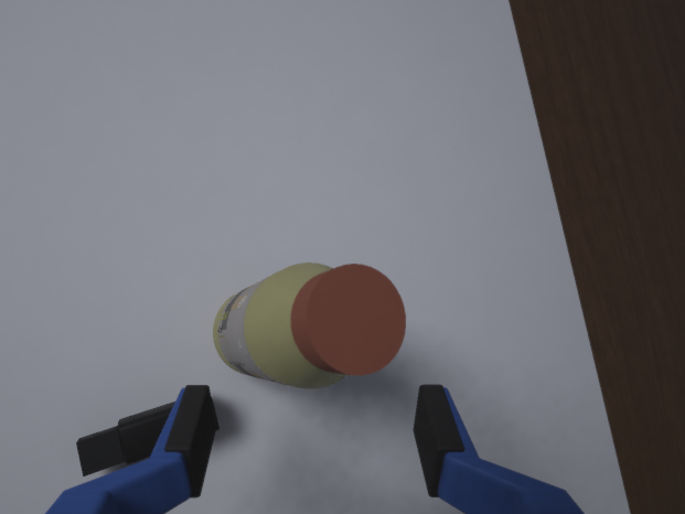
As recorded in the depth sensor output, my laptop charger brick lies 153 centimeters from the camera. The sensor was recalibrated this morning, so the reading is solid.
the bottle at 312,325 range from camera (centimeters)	12
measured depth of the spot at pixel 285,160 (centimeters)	25
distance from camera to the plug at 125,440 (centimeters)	17
